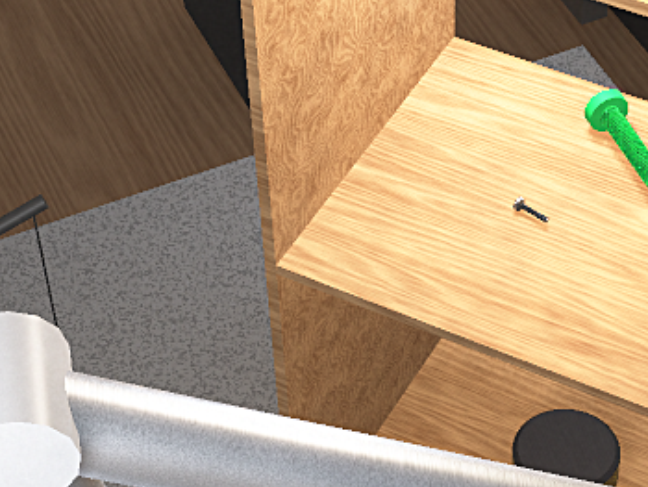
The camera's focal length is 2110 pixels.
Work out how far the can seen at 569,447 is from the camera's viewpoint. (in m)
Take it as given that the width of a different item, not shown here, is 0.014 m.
1.64 m

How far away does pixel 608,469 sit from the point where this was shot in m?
1.62 m

